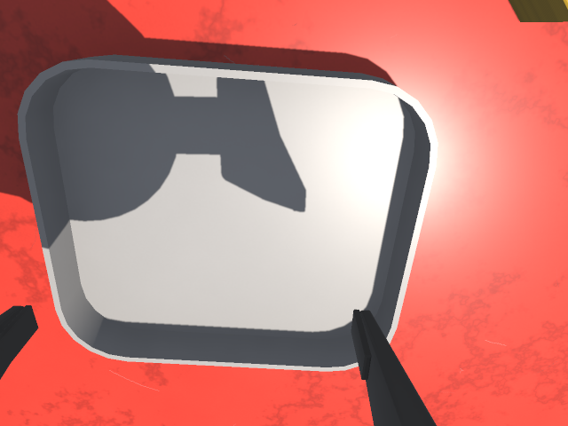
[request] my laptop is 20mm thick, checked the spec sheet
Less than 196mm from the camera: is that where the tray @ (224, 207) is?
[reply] Yep.
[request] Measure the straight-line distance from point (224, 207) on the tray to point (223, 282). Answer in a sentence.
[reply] In the real scene, point (224, 207) on the tray and point (223, 282) are separated by 35mm, point to point.
